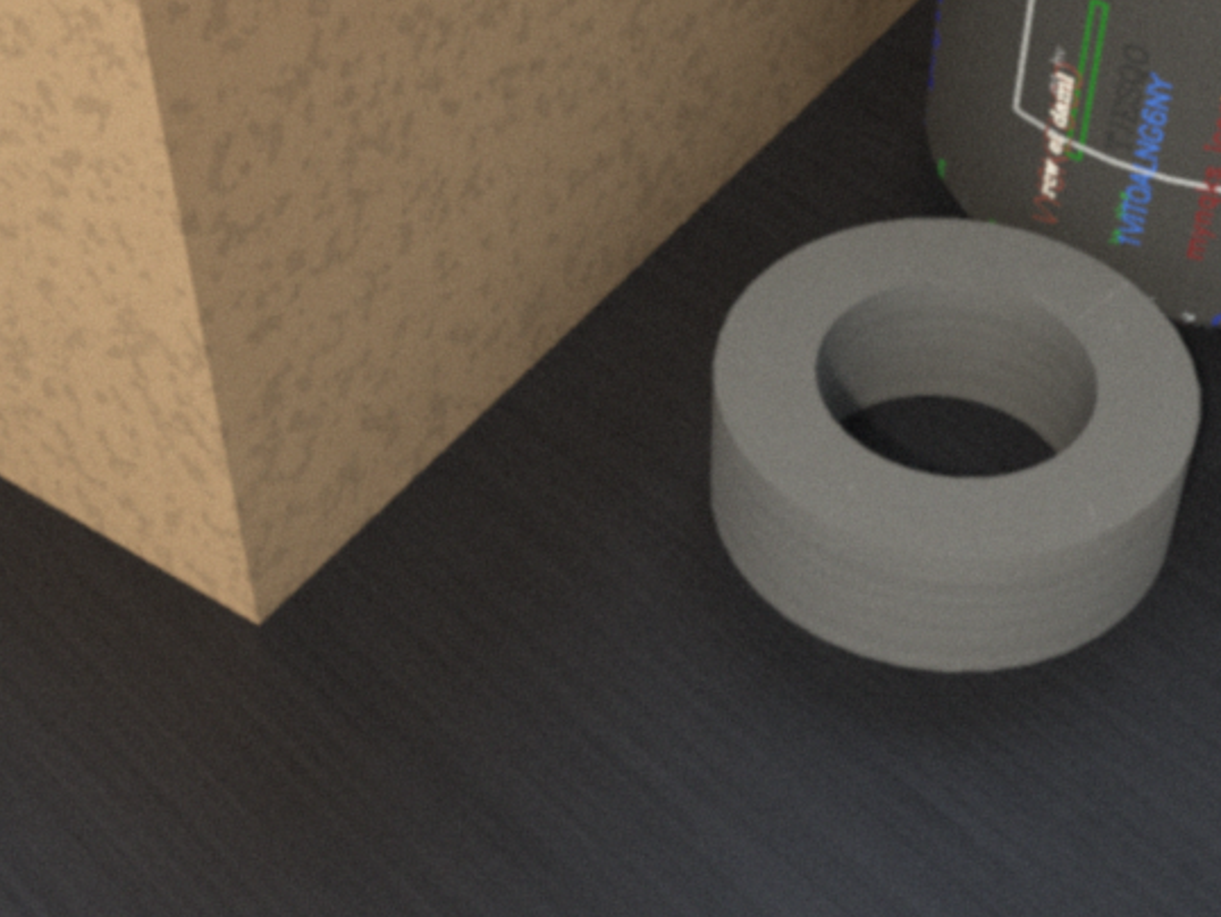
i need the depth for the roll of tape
232 millimetres.

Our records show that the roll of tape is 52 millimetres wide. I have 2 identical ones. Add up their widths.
104 millimetres.

